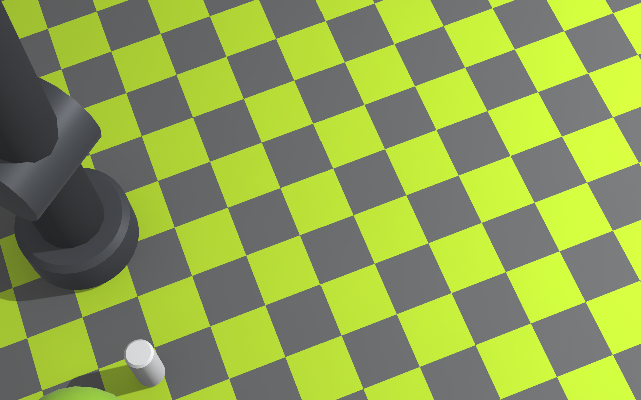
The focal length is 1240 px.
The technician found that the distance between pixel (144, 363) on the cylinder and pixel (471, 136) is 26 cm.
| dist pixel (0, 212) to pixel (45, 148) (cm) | 17 |
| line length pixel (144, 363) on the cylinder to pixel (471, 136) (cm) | 26 |
